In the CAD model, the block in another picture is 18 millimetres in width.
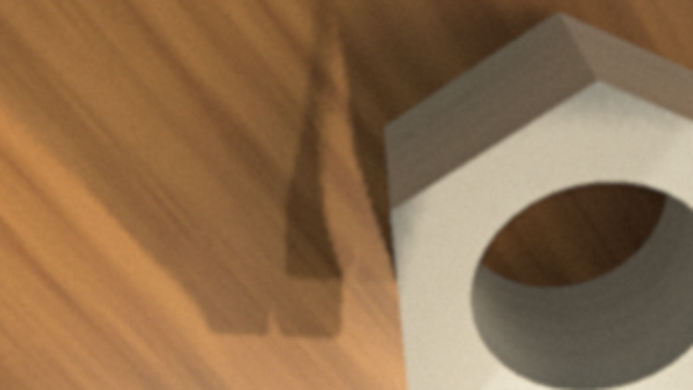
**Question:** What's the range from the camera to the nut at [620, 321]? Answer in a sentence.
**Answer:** Seen from the camera, the nut at [620, 321] lies at a depth of 118 millimetres.

